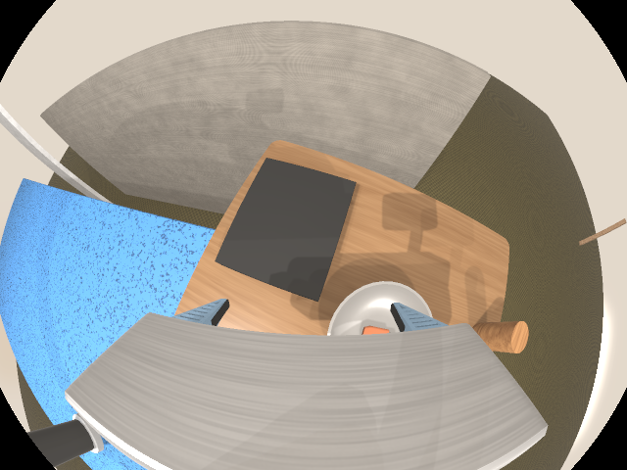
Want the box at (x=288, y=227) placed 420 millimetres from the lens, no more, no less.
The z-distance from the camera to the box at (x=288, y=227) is 239 millimetres.
